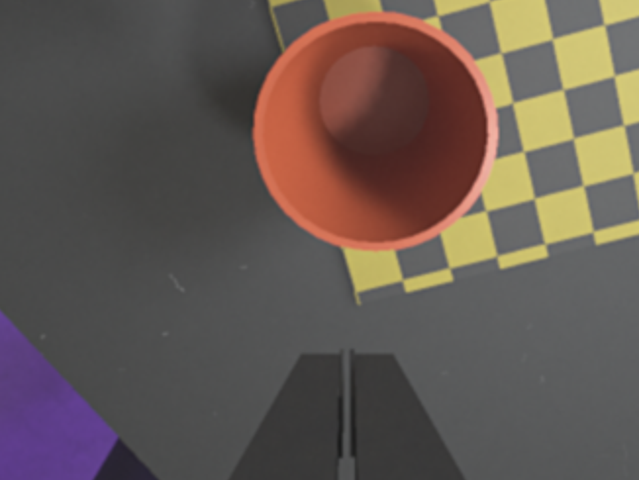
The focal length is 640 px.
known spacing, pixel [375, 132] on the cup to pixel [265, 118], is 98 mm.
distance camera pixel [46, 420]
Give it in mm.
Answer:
around 1531 mm
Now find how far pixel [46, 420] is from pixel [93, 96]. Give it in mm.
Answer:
around 1382 mm
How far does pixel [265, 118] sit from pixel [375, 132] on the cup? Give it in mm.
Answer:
98 mm
